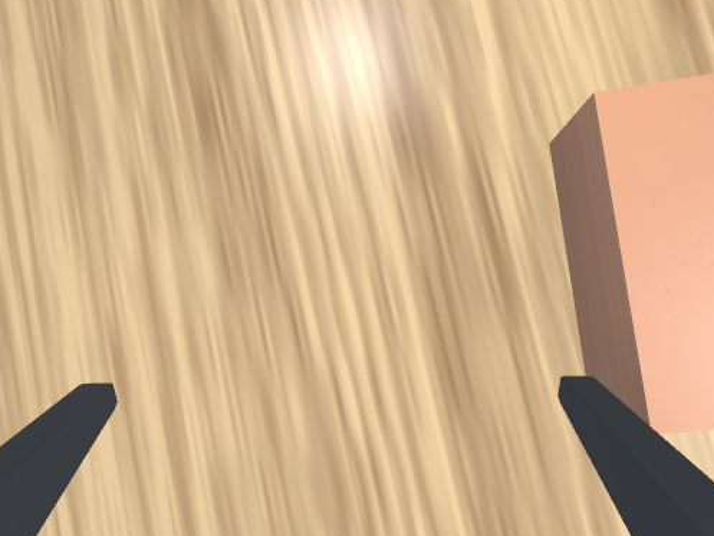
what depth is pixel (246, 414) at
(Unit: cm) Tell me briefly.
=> It's about 14.1 cm away.
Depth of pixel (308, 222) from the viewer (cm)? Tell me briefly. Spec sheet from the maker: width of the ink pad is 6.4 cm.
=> 14.4 cm.
